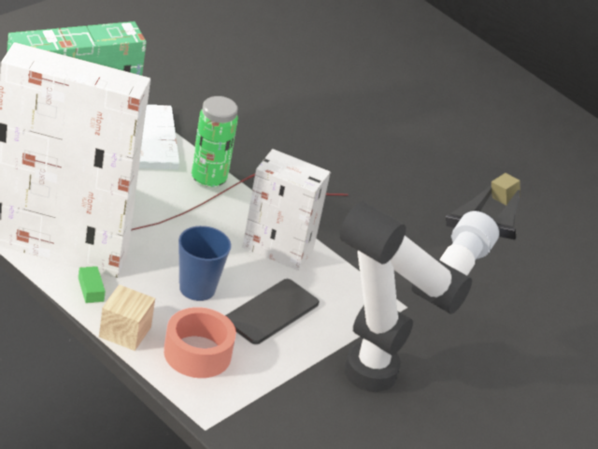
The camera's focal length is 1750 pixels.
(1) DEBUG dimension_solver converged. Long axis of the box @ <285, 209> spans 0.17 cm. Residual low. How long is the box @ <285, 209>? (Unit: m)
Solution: I think there's been a mix-up: it looks like 0.17 m, not 0.17 cm.
